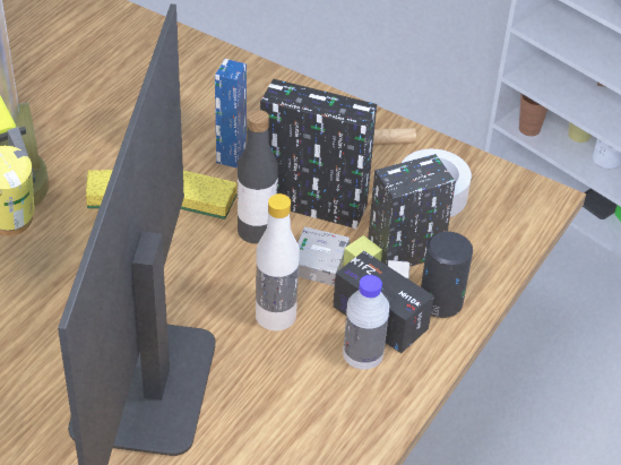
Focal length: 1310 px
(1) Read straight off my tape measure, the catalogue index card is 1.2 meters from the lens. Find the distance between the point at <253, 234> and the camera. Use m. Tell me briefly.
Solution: Roughly 2.01 m from the viewpoint.
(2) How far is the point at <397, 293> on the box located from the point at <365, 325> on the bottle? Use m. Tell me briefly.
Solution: Around 0.1 m.
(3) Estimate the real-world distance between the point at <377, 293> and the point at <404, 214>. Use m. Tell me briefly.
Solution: It comes to 0.18 m.
